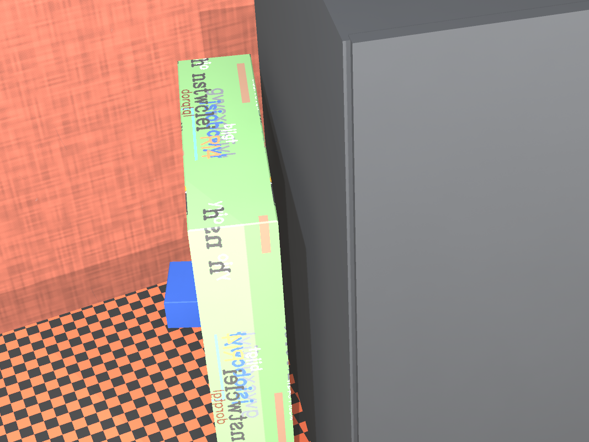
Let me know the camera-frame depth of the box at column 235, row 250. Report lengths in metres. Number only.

0.646

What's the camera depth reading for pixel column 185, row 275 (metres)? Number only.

0.99

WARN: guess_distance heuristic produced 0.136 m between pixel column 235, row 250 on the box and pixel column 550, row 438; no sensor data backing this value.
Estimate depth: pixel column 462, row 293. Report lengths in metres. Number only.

0.583

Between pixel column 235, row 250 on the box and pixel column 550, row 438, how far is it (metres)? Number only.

0.23

